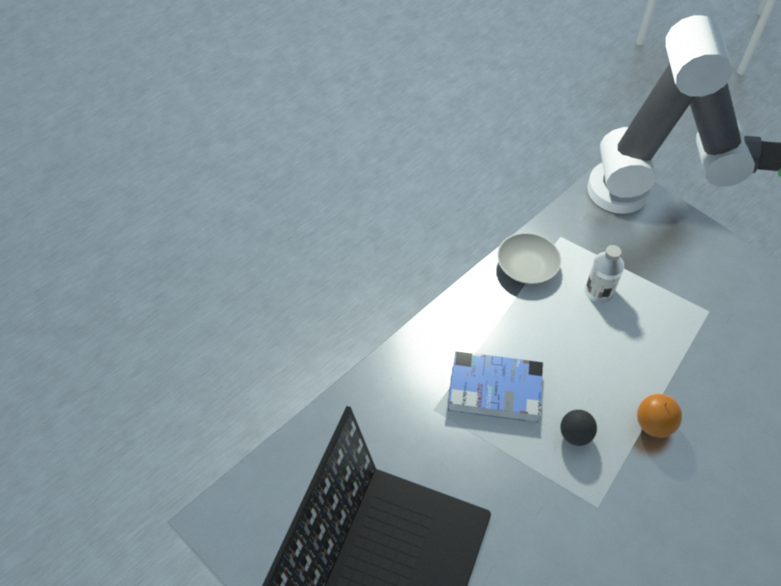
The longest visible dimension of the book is 0.17 m.
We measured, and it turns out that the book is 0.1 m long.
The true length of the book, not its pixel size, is 0.1 m.
